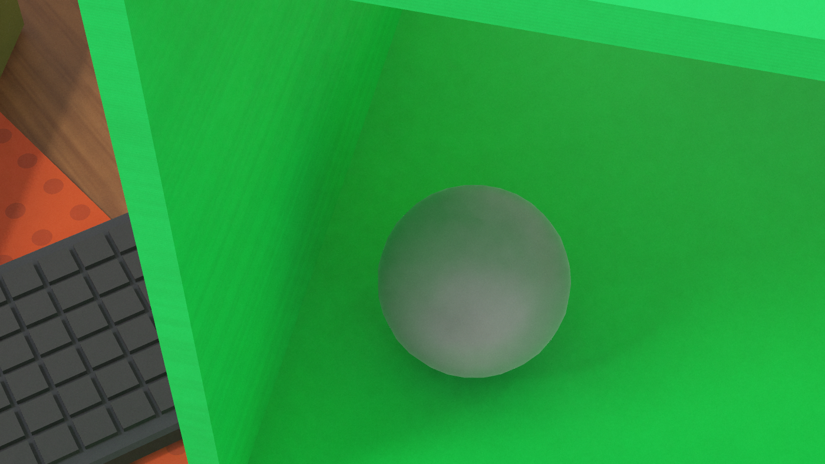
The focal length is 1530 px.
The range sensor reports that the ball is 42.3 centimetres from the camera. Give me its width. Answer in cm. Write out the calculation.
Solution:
Distance from the camera = 42.3 cm (given)
Opposite edges: (378, 281), (570, 281)
Size in the image = 570 − 378 = 192 px
True size = distance from the camera × size in the image / focal length = 42.3 × 192 / 1530 = 5.3 cm
